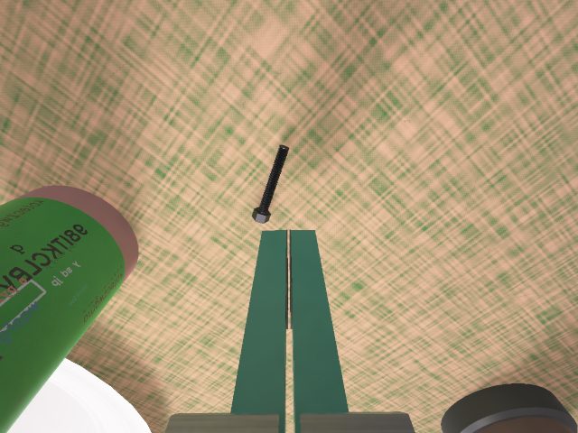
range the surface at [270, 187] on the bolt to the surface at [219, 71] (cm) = 5.3
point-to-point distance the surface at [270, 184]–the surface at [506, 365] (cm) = 21.4
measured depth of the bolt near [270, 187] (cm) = 13.6
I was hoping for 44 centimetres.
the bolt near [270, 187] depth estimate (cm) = 13.6
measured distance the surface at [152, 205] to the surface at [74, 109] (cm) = 5.2
